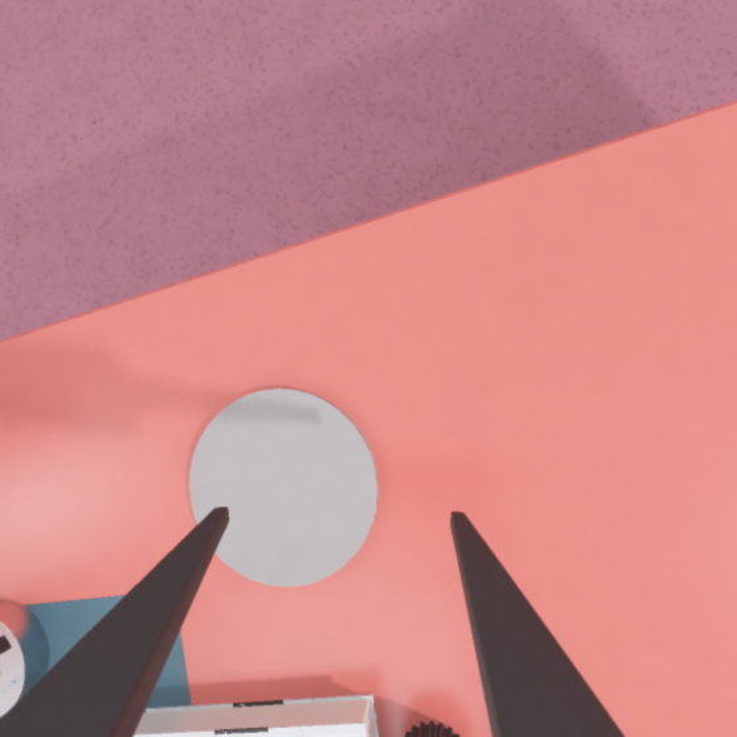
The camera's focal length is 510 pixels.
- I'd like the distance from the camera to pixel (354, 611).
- about 22.9 cm
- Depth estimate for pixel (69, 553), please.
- about 25.6 cm
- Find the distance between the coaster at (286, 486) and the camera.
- about 23.1 cm
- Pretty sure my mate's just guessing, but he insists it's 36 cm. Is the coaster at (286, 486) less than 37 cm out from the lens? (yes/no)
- yes
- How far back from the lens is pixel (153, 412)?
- about 24.9 cm
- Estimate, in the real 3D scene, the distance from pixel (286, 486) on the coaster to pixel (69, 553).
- about 12.4 cm
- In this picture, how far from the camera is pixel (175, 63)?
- about 104 cm
